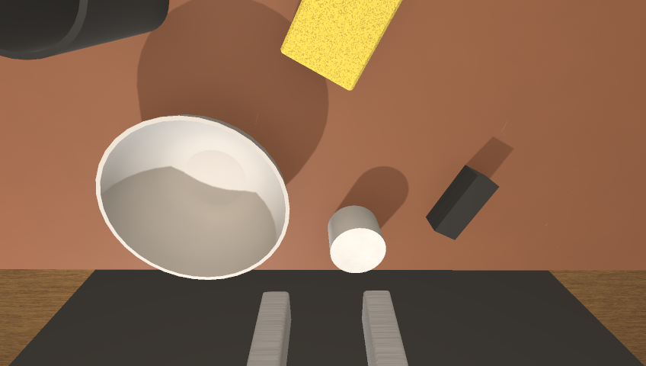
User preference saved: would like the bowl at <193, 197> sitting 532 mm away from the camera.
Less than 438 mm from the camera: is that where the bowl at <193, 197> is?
Yes
